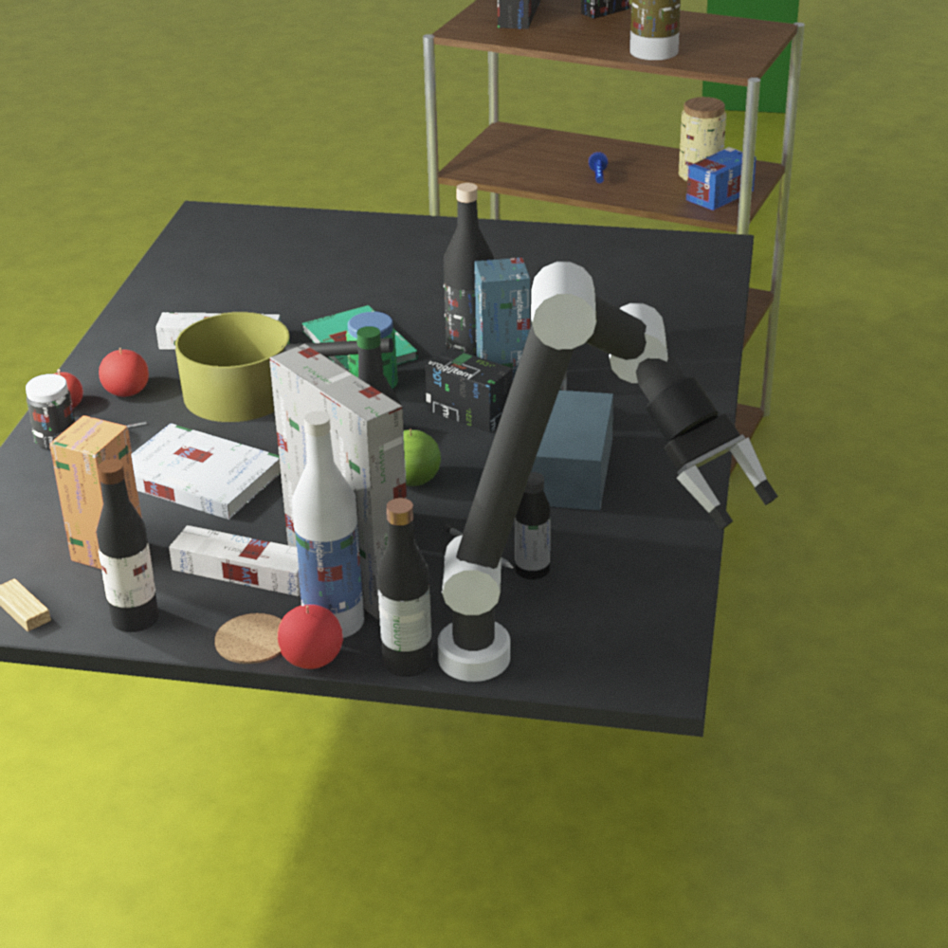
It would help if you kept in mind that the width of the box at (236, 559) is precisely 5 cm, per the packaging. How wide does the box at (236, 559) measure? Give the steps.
True size: about 5.0 cm (from the question)
Answer: 5.0 cm
